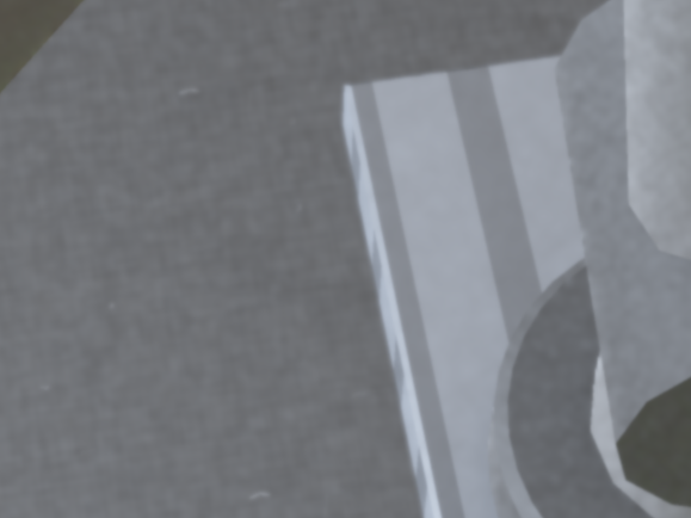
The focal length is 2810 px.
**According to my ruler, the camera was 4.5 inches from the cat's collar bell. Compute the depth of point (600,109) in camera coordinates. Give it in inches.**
~28.8 inches.

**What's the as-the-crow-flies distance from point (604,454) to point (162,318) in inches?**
~36.9 inches.

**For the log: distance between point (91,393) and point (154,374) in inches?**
~1.6 inches.

